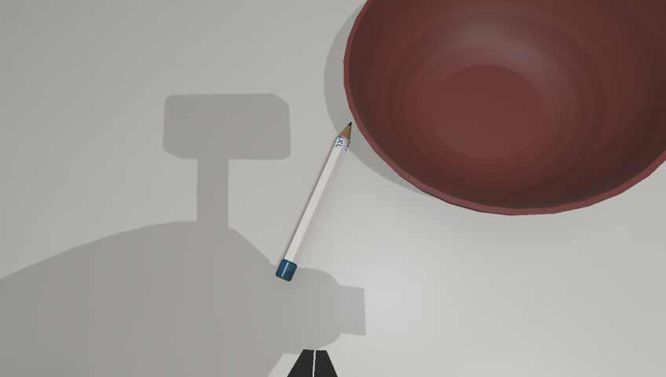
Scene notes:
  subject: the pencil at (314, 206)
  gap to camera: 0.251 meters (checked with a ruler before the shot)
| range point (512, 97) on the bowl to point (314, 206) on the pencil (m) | 0.151 |
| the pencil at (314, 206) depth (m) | 0.251 |
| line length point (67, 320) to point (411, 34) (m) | 0.305 |
